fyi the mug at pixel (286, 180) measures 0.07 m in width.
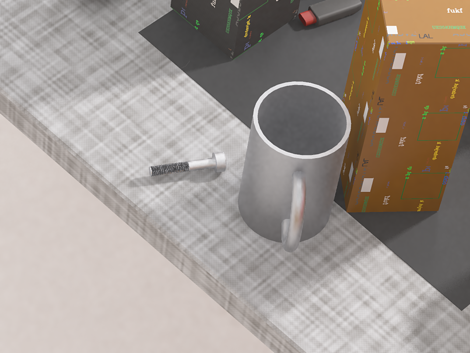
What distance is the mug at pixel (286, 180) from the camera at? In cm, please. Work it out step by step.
Physical size ≈ 7.0 cm (your figure)
Edges: (246, 154), (339, 177)
Apparent size = √((339 - 246)² + (177 - 154)²) = 96 px
Focal length ≈ 2130 px
Depth = focal length × physical size / apparent size = 2130 × 7.0 / 96 = 155.3 cm
